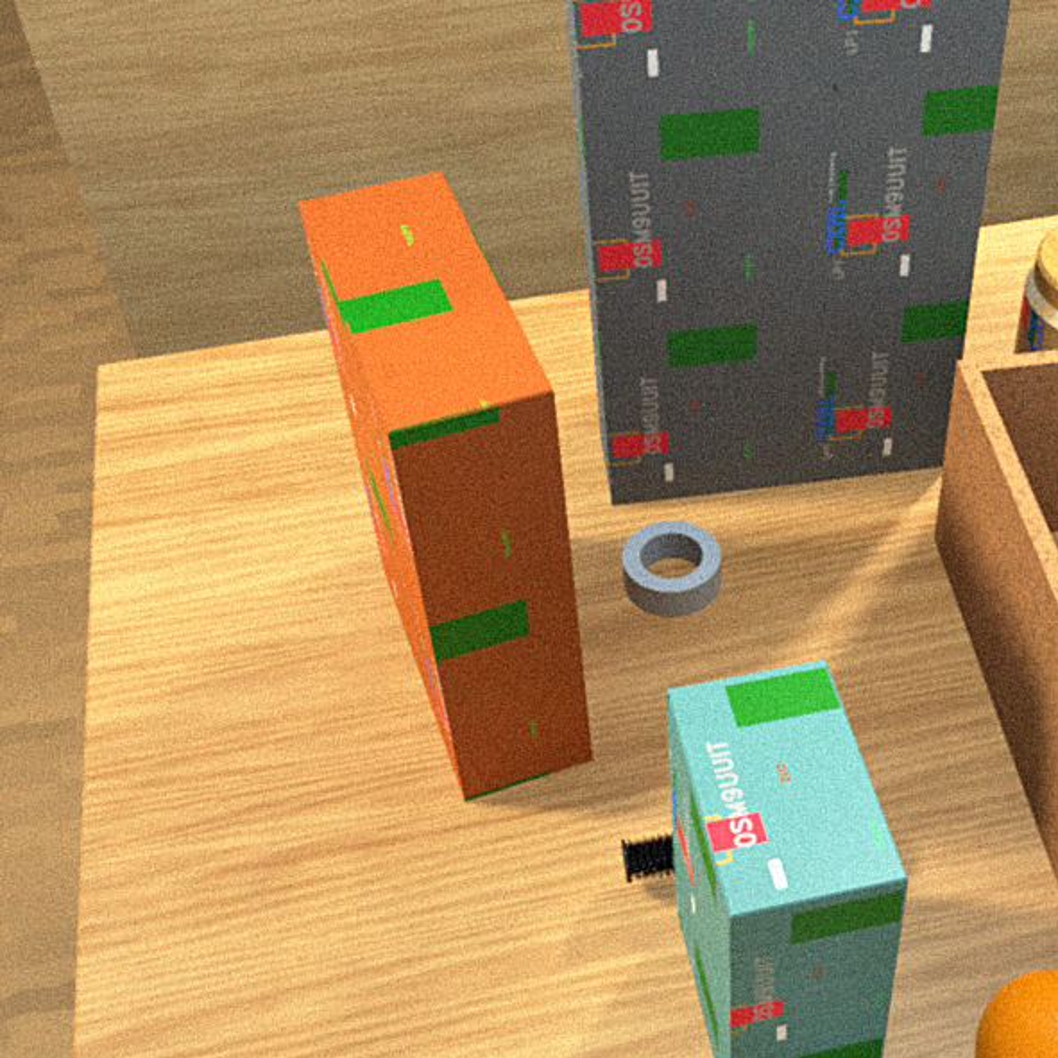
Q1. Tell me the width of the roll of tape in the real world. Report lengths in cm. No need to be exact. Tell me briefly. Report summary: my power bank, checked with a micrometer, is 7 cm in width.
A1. 5 cm wide.

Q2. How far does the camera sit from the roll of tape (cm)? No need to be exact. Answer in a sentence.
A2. The depth is 78 cm.

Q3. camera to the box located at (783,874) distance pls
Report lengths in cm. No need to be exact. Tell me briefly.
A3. 51 cm from the camera.

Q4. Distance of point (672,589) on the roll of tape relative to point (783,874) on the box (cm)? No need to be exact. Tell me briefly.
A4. Estimated: 28 cm.

